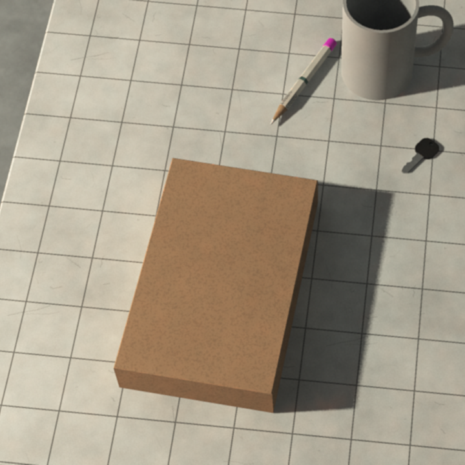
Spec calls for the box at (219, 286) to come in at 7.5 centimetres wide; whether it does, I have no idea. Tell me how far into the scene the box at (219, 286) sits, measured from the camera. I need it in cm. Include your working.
Actual span ≈ 13.8 cm
Opposite edges: (141, 267), (297, 300)
Apparent span = √((297 - 141)² + (300 - 267)²) = 159 px
Focal length ≈ 1380 px
Depth = focal length · actual span / apparent span = 1380 · 13.8 / 159 = 119.8 cm
